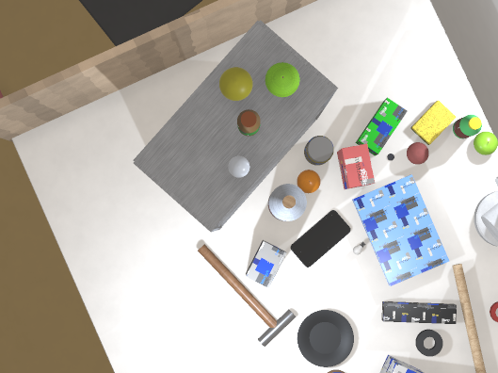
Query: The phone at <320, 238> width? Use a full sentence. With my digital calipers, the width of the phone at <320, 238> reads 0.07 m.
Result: The true width of the phone at <320, 238> is 0.07 m.
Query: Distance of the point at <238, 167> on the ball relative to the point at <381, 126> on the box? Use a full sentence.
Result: The 3D distance between the point at <381, 126> on the box and the point at <238, 167> on the ball comes to 0.7 m.
